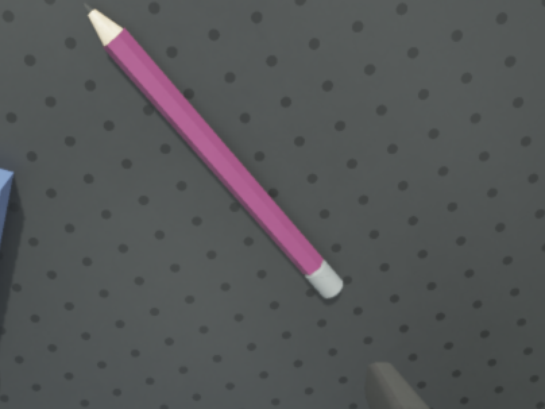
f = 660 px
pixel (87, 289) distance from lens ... 20.9 cm
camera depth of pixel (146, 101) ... 18.9 cm
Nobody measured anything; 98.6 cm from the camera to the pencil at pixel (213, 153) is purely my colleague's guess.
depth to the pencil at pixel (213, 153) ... 18.9 cm
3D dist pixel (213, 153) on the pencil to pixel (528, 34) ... 9.4 cm
